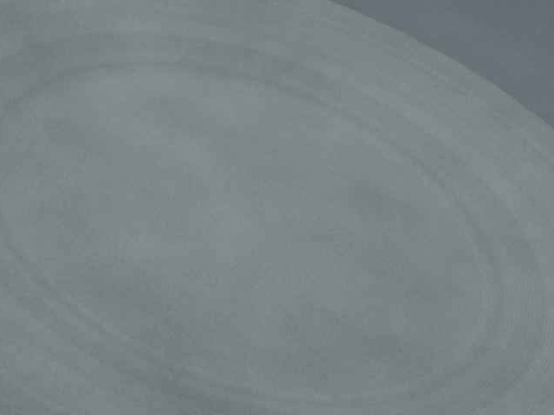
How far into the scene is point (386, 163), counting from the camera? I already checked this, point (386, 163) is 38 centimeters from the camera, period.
38 centimeters.
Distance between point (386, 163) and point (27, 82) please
13.8 centimeters.
